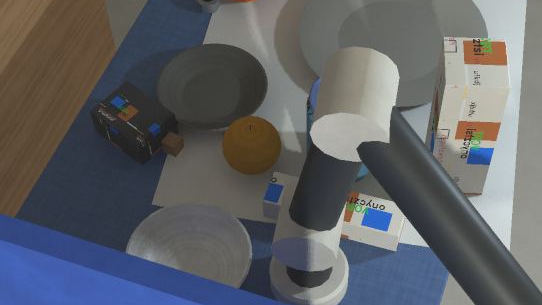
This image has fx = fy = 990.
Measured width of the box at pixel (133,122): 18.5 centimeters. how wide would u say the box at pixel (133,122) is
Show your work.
Real span ≈ 18.5 cm (from the question)
Answer: 18.5 cm
